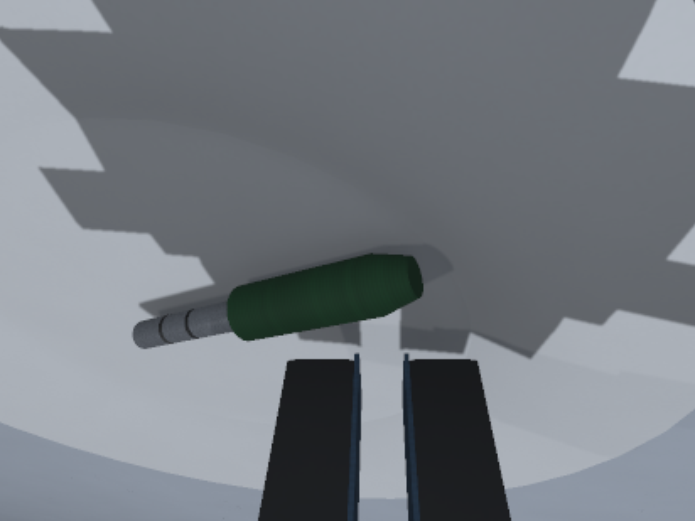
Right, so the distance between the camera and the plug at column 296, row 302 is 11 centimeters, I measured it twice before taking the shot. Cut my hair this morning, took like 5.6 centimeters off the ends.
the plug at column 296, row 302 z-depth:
11 centimeters
